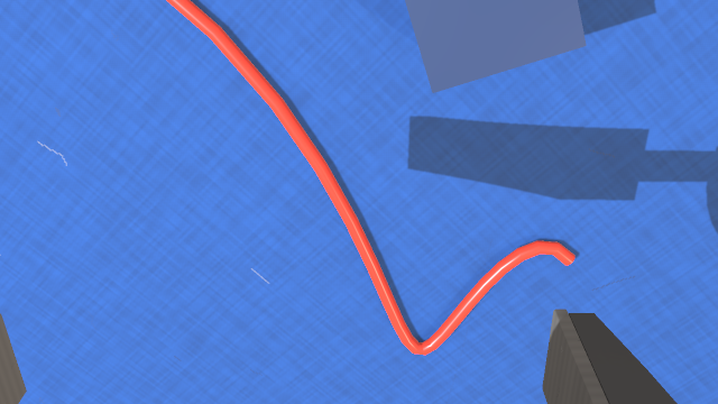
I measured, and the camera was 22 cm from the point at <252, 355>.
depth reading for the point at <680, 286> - 19.9 cm
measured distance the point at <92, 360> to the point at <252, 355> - 5.7 cm
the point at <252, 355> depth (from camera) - 22 cm
